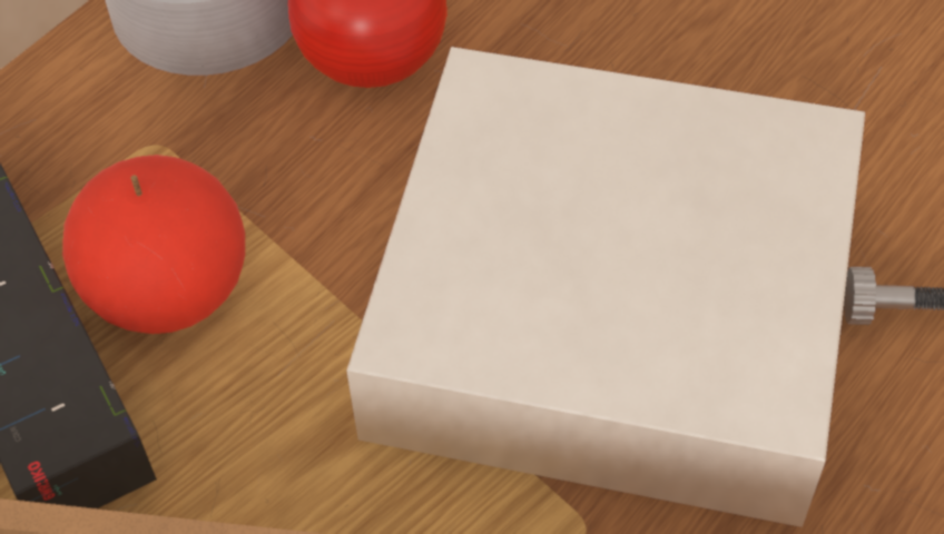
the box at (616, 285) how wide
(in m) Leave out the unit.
0.177
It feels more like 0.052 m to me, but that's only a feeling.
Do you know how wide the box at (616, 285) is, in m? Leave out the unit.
0.177
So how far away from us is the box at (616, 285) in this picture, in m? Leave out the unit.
0.603
